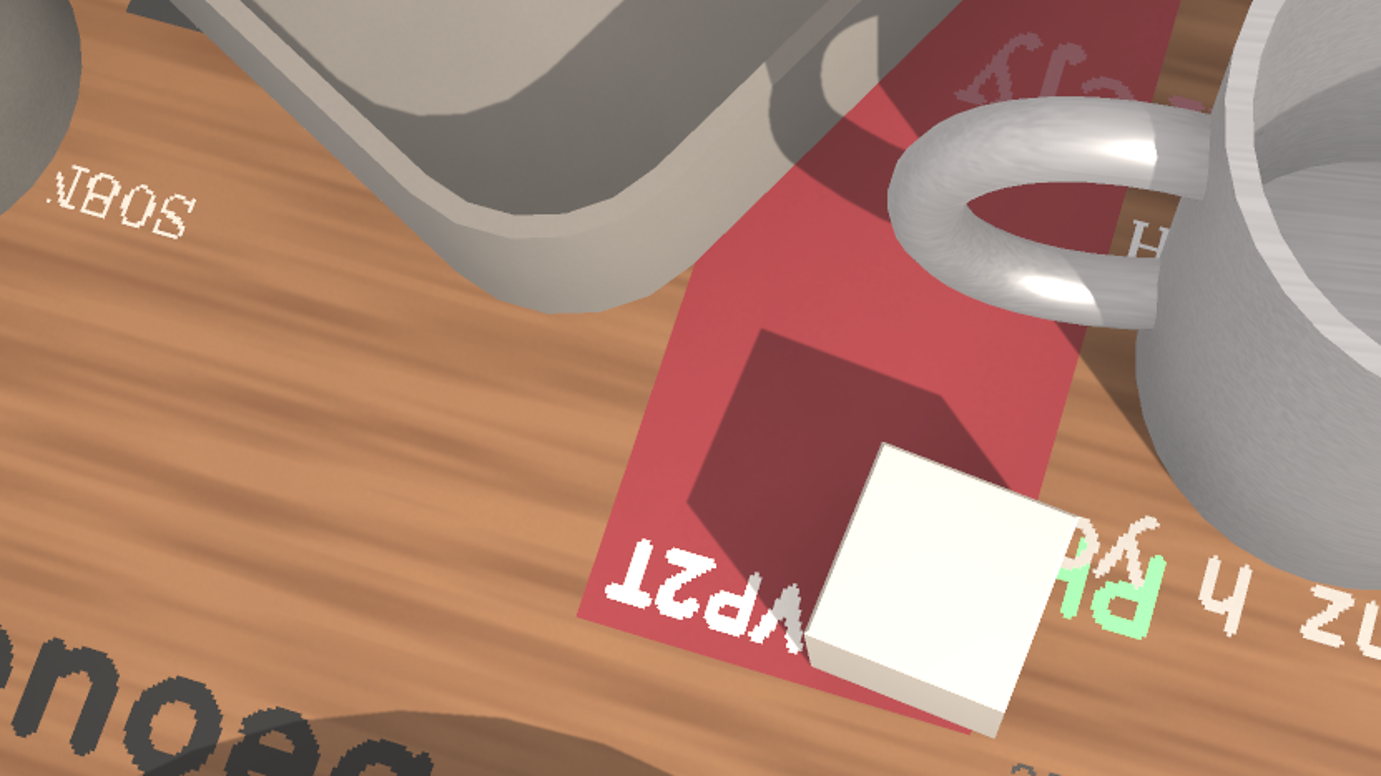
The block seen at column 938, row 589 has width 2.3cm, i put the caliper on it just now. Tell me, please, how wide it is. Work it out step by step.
True size: about 2.3 cm, as given
Answer: 2.3 cm
